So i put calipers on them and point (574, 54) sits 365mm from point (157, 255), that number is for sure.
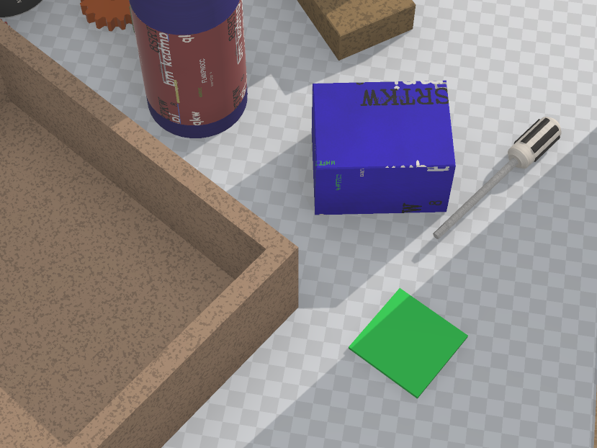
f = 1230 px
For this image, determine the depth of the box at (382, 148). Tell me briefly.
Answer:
The camera is 844mm from the box at (382, 148).
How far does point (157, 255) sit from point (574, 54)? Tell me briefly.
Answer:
No need to estimate: it's 365mm.
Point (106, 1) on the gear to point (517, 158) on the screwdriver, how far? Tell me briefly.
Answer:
It comes to 347mm.
